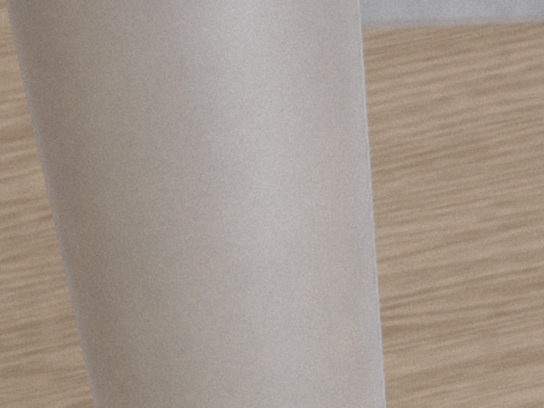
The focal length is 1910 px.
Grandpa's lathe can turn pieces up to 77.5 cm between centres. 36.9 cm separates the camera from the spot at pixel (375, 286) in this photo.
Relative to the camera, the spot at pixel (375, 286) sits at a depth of 36.9 cm.
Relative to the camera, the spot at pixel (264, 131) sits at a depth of 31.3 cm.
